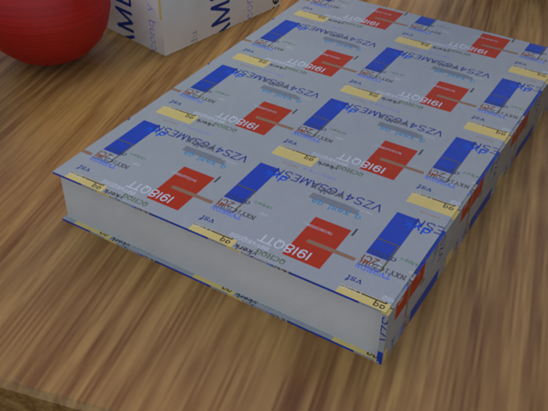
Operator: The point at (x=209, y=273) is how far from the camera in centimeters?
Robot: 28.4
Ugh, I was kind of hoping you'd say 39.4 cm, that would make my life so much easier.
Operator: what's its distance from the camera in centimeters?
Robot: 28.4
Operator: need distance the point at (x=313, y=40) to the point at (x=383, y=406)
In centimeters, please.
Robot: 20.8
